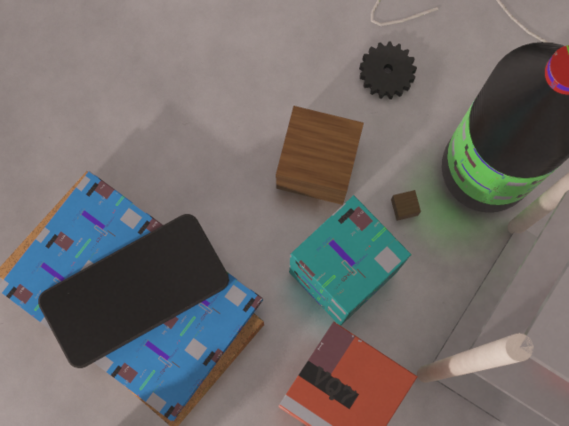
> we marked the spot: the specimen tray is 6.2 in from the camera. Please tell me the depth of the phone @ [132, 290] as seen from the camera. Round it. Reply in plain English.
Approximately 38 in.
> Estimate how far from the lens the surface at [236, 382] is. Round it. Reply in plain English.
Approximately 40 in.
